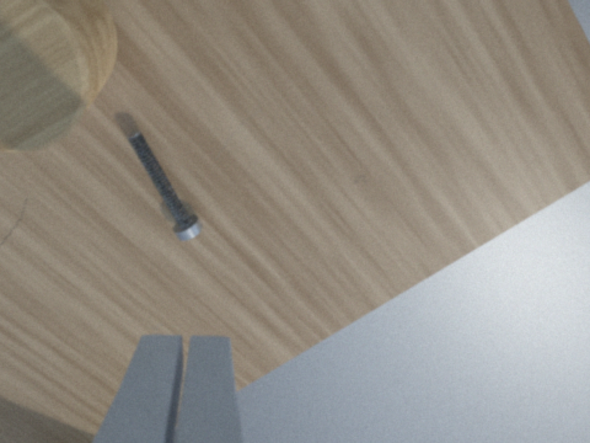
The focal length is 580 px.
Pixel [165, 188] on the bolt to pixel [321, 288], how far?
around 0.06 m
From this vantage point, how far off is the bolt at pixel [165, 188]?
around 0.15 m
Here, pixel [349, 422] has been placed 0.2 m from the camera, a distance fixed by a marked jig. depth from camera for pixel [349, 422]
0.2 m
